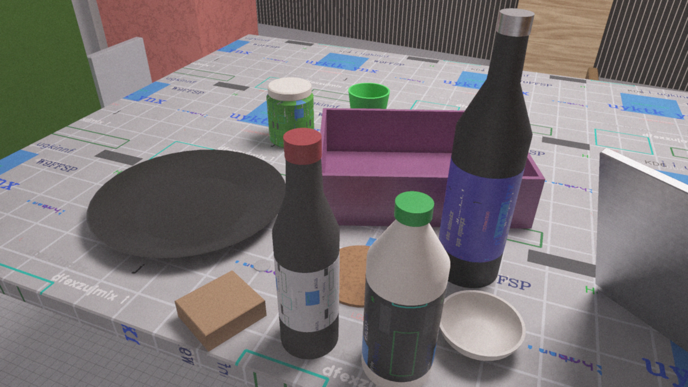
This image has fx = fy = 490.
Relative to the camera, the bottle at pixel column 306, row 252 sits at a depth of 414 millimeters.
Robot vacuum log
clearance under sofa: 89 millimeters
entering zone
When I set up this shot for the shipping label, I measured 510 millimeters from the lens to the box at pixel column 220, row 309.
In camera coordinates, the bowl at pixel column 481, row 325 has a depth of 524 millimeters.
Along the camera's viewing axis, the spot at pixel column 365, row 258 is 611 millimeters out.
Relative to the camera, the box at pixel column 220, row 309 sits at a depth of 510 millimeters.
